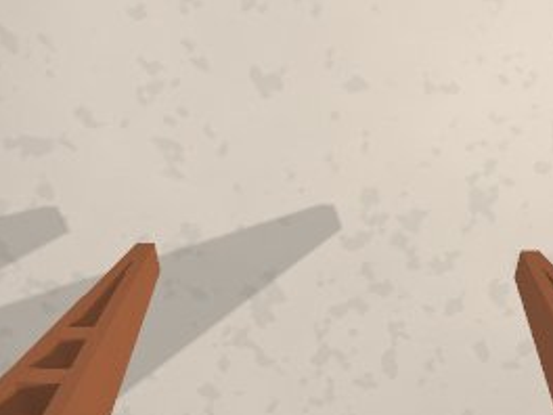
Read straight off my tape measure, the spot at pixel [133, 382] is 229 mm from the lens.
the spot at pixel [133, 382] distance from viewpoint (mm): 229
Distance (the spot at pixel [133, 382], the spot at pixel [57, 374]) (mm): 115
